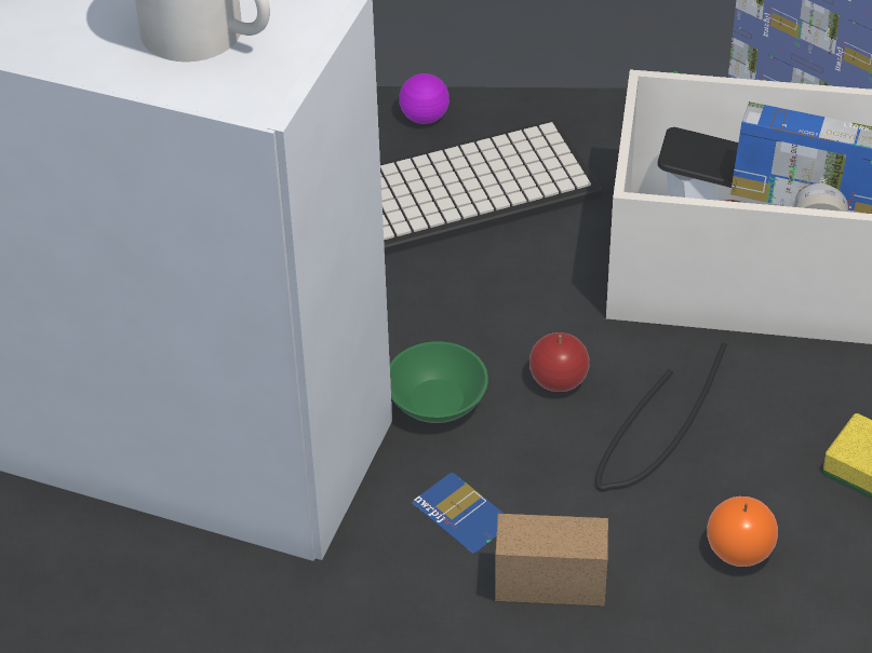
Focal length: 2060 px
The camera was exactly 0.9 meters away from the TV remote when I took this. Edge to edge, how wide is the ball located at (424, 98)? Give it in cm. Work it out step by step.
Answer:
Distance ~ 232.9 cm
Endpoints: (399, 98), (448, 98)
Apparent span = 448 - 399 = 49 px
True span = distance * apparent span / focal length = 232.9 * 49 / 2060 = 5.5 cm
